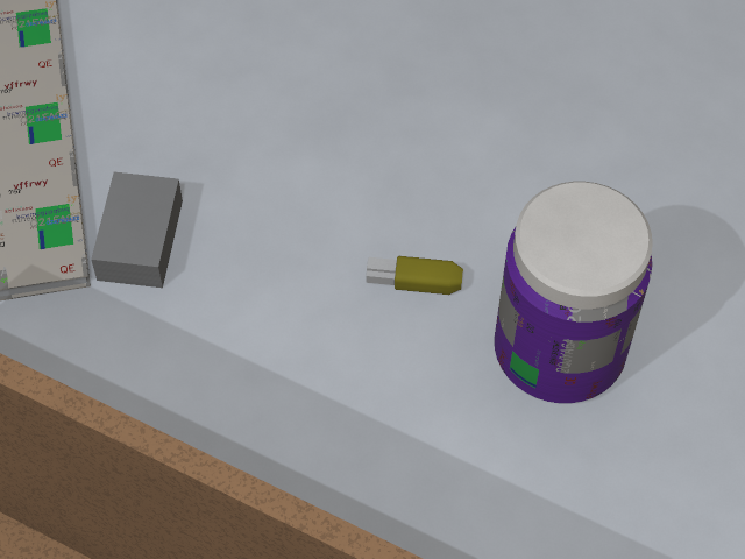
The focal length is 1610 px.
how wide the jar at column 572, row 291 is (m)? 0.065
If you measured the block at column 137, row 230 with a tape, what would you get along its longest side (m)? 0.059
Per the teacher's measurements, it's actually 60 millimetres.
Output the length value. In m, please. 0.06
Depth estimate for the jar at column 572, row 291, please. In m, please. 0.724
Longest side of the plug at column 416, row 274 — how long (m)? 0.049
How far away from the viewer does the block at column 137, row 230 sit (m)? 0.843
